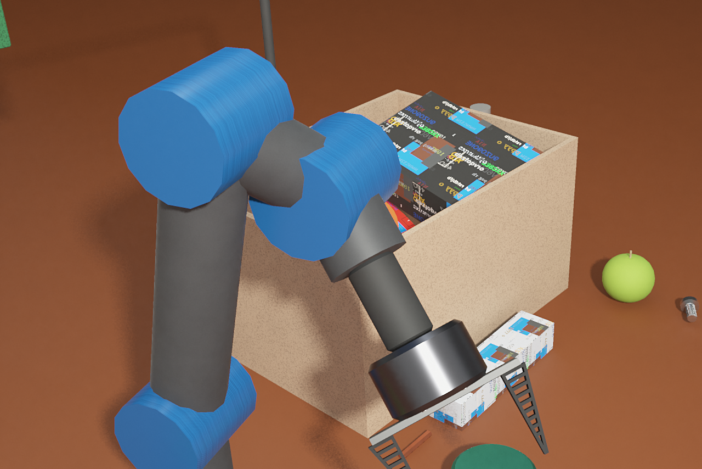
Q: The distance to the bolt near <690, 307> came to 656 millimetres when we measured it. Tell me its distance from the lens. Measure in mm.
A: The answer is 656 millimetres.
